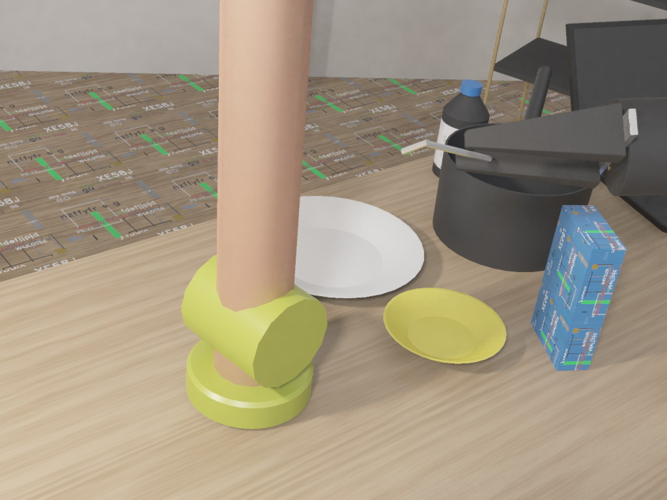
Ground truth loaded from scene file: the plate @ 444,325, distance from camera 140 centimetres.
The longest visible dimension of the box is 21.9 centimetres.
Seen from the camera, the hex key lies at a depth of 99.3 centimetres.
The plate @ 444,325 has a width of 17 centimetres.
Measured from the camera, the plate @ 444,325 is 140 centimetres away.
